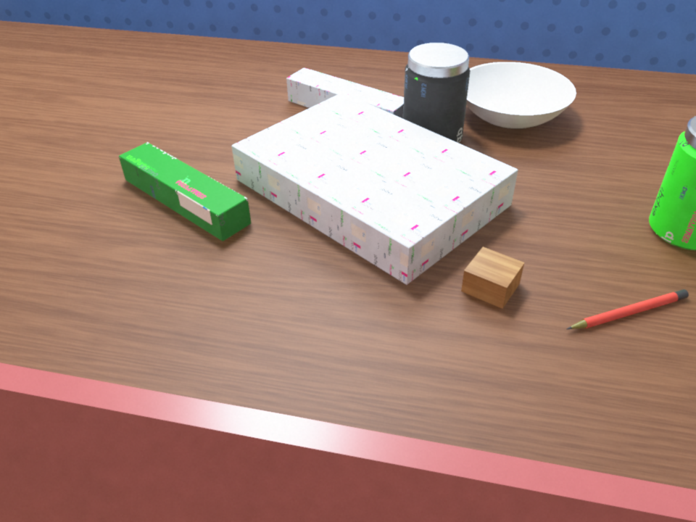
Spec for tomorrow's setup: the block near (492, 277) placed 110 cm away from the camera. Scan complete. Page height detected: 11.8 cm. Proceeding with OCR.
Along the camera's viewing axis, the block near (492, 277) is 62.5 cm out.
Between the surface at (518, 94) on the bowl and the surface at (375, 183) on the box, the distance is 37.3 cm.
